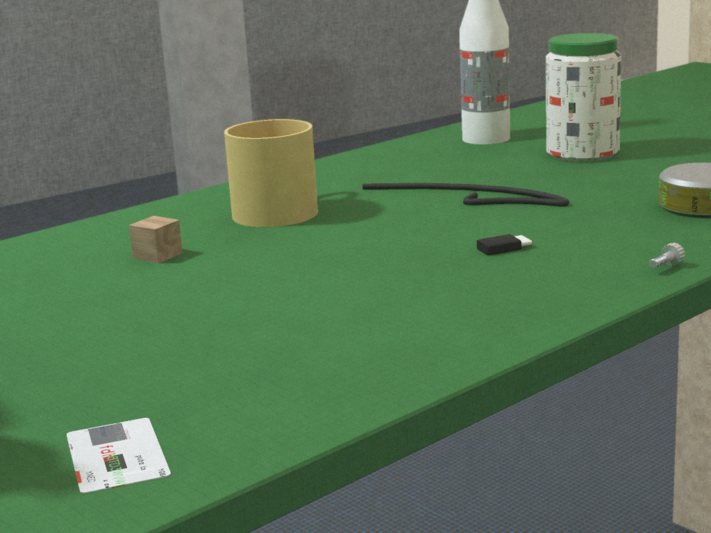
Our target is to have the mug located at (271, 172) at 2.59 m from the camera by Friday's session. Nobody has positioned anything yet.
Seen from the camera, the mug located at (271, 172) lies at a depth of 1.186 m.
